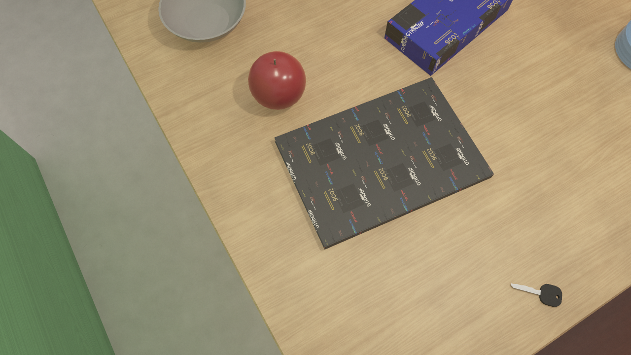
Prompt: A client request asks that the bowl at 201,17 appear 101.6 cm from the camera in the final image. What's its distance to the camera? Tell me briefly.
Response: Seen from the camera, the bowl at 201,17 lies at a depth of 73 cm.

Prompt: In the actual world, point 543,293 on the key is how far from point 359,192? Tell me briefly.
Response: Straight-line distance, point 543,293 on the key to point 359,192: 24.3 cm.

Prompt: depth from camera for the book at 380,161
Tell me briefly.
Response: The book at 380,161 sits 62.7 cm from the camera.

